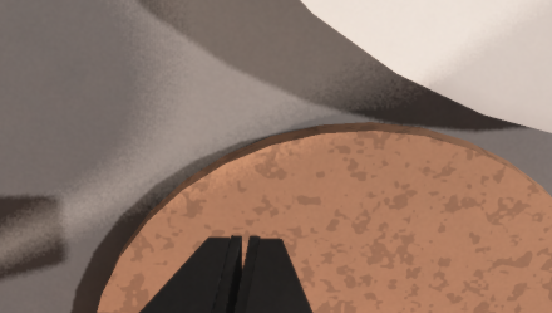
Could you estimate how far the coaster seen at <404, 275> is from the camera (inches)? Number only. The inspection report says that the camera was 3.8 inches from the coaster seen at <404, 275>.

3.8

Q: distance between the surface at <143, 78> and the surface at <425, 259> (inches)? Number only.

1.6

